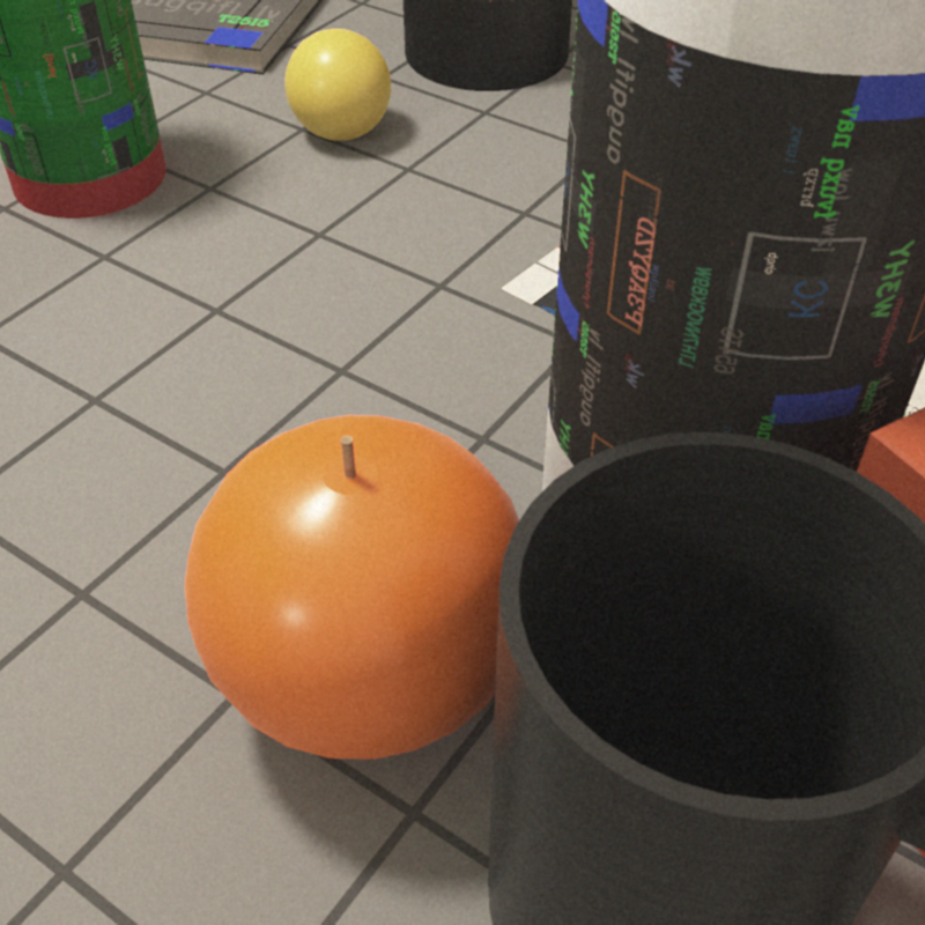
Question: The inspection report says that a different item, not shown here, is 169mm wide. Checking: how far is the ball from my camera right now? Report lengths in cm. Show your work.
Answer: Real size ≈ 4.1 cm
Opposite edges: (286, 84), (390, 84)
Apparent size = 390 - 286 = 104 px
Focal length ≈ 1130 px
Distance from the camera = focal length * real size / apparent size = 1130 * 4.1 / 104 = 44.5 cm
